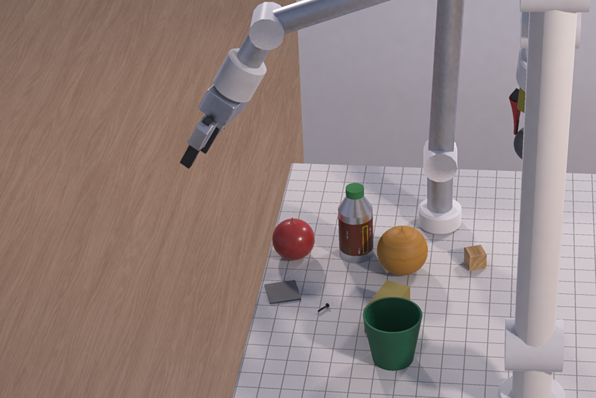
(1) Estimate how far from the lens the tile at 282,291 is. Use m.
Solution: 2.54m
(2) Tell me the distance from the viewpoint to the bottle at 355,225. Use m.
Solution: 2.56m
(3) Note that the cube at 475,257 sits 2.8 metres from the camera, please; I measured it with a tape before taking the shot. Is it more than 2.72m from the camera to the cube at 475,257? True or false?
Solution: true
